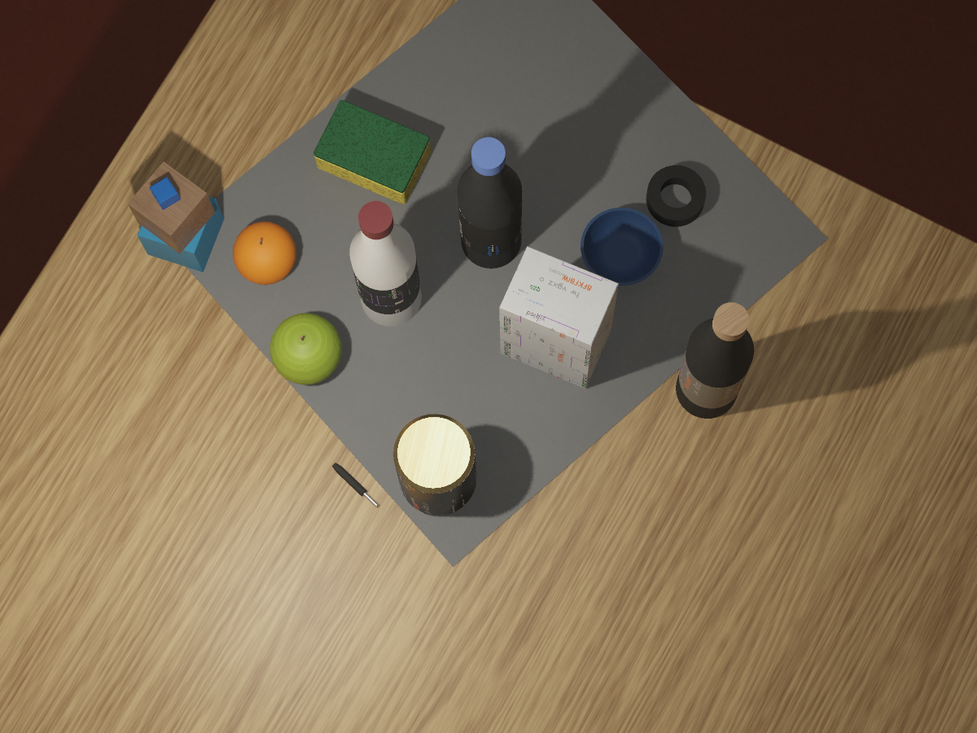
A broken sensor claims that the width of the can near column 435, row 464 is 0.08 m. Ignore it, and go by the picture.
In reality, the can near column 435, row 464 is 0.07 m wide.
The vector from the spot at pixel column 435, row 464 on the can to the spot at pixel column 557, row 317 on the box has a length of 0.17 m.
